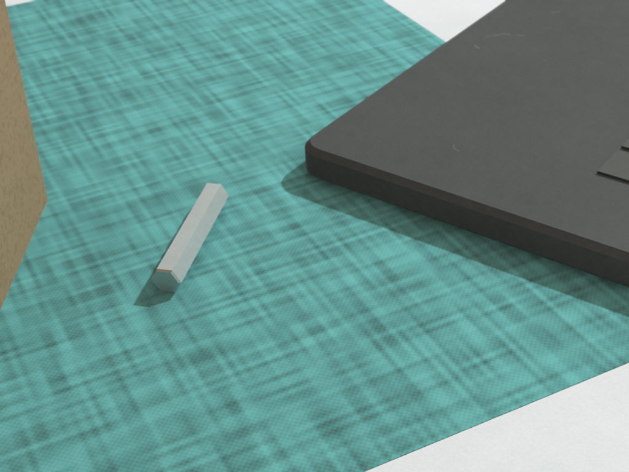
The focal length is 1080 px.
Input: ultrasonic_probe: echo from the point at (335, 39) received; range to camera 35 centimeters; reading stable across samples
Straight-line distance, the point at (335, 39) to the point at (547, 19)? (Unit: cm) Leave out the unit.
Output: 6.7
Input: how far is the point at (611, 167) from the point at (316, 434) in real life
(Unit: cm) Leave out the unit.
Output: 10.5
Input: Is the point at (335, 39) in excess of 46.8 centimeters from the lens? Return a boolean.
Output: False
